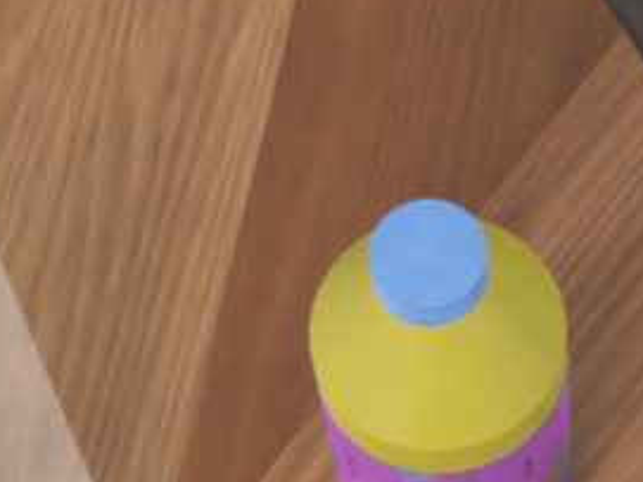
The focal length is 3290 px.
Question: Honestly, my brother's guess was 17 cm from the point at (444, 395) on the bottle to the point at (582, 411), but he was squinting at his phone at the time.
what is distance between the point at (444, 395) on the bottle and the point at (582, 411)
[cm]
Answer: 14.2

